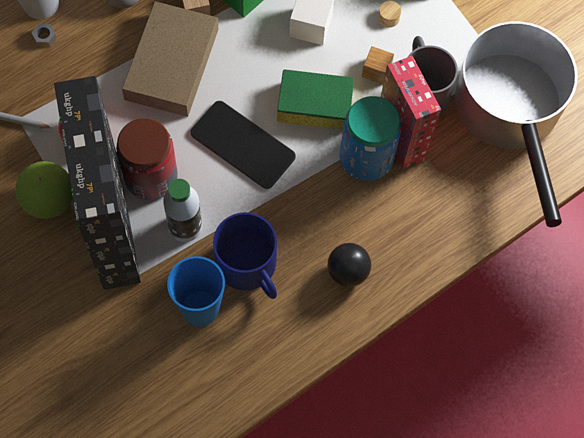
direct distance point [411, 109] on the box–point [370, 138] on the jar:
0.07 meters
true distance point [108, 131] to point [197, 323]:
0.3 meters
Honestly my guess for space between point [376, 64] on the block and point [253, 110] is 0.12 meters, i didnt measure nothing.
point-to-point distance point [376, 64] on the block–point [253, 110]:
0.2 meters
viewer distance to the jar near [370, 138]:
1.68 meters
